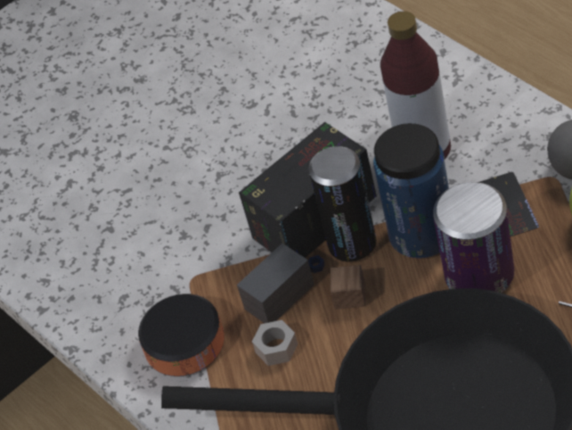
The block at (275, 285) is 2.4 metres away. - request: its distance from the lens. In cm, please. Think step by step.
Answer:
Depth = 240.0 cm (your figure)
No estimate is needed, so the answer is 240.0 cm.
